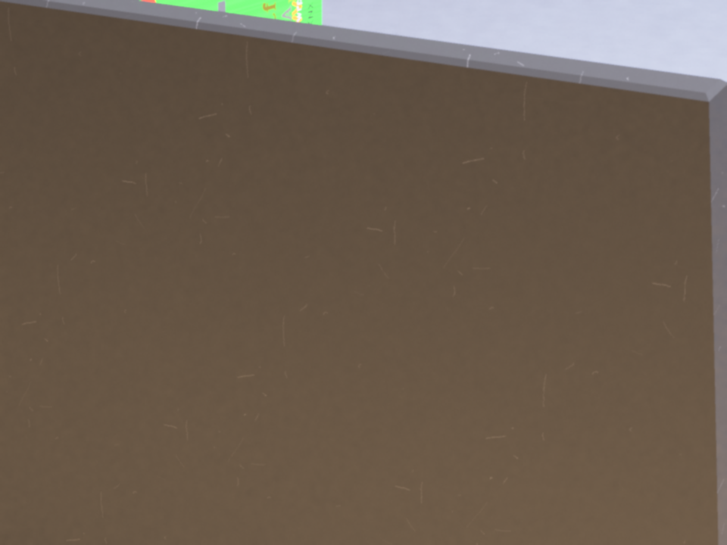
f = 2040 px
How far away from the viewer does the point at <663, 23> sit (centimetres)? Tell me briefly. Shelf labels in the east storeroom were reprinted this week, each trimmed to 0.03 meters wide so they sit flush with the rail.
451.5 cm, roughly.
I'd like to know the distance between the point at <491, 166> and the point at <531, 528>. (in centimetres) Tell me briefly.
My estimate is 7.7 cm.
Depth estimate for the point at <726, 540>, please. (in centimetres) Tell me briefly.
It's about 37.4 cm away.
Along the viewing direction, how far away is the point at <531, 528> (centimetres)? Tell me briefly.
Its depth is about 39.4 cm.
